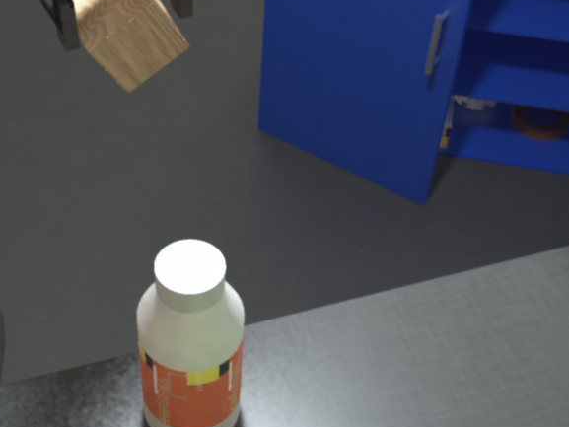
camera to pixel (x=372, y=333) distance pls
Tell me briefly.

538 mm, roughly.

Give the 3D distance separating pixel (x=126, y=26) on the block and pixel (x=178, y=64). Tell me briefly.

That's roughly 1508 mm.

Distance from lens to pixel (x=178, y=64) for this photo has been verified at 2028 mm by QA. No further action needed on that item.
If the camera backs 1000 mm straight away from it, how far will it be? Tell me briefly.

That comes to 3028 mm.

